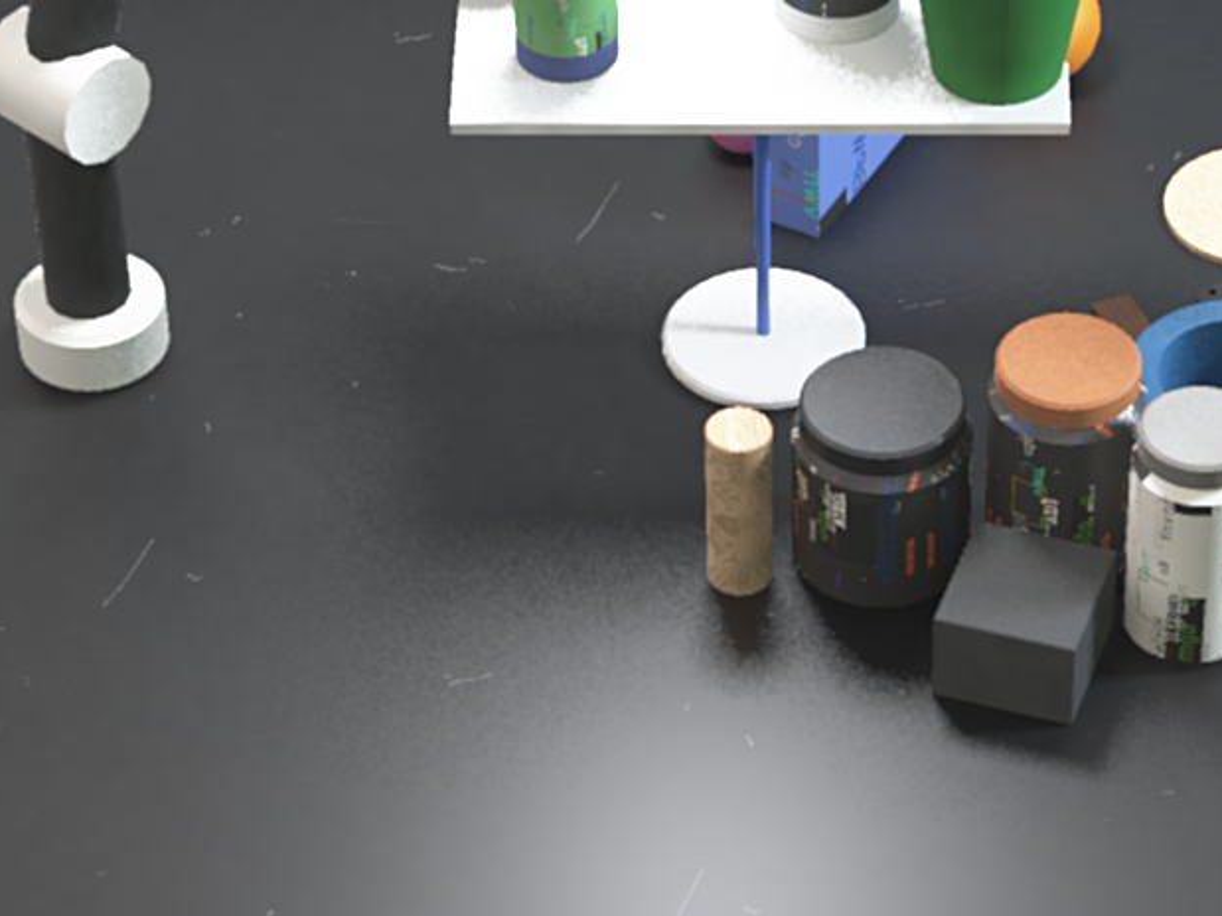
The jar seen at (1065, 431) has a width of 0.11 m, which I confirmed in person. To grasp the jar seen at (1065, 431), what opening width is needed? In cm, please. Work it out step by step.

True size = 11.0 cm (as stated)
Answer: 11.0 cm
